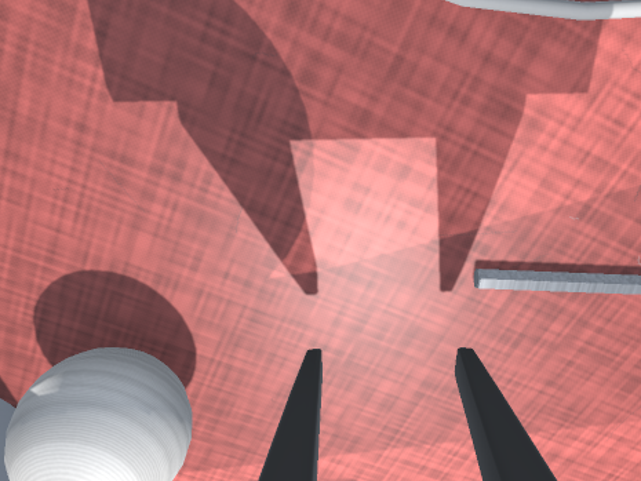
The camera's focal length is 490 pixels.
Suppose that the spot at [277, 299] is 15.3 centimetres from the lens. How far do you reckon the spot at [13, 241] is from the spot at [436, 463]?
It comes to 16.1 centimetres.

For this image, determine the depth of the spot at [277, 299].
You said it's 15.3 centimetres.

